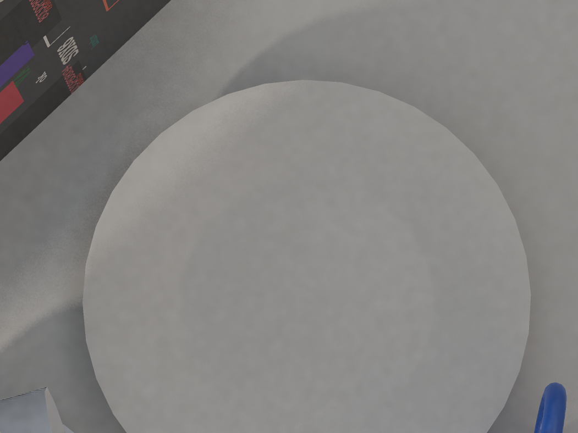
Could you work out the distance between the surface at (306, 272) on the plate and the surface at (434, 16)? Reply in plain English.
As the crow flies, the surface at (306, 272) on the plate to the surface at (434, 16) is 0.14 m.
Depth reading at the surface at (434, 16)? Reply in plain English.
Relative to the camera, the surface at (434, 16) sits at a depth of 1.31 m.
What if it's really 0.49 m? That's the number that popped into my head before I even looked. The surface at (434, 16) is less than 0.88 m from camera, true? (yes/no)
No
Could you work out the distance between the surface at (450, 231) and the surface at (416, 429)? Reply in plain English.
Measured in 3D, the distance from the surface at (450, 231) to the surface at (416, 429) is 0.1 m.
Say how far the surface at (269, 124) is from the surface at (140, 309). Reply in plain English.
From the surface at (269, 124) to the surface at (140, 309) it is 0.11 m.
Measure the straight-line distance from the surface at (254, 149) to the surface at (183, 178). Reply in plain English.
Between the surface at (254, 149) and the surface at (183, 178), the distance is 0.04 m.
